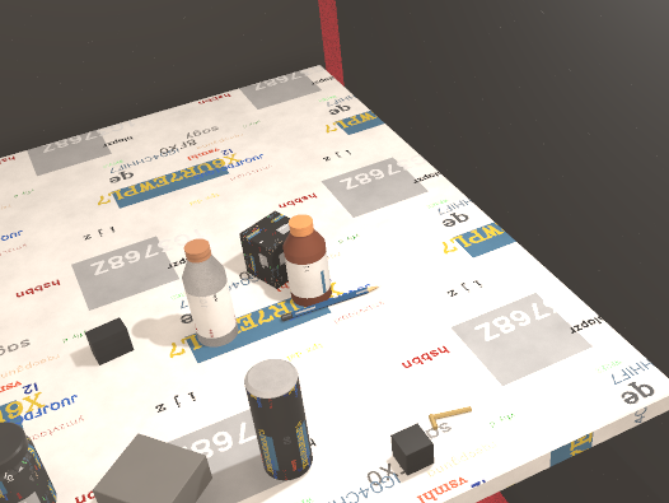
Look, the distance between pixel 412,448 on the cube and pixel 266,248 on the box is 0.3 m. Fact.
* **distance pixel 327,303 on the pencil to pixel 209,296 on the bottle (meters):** 0.136
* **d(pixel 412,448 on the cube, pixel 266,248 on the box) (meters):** 0.3
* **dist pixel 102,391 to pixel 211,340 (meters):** 0.119
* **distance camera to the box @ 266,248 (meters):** 0.956
